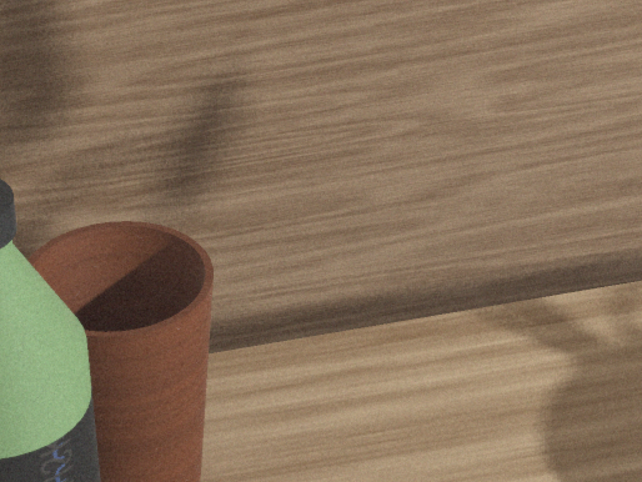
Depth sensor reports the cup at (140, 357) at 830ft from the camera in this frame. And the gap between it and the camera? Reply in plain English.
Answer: I think there's been a mix-up: it looks like 5.4ft, not 830ft.
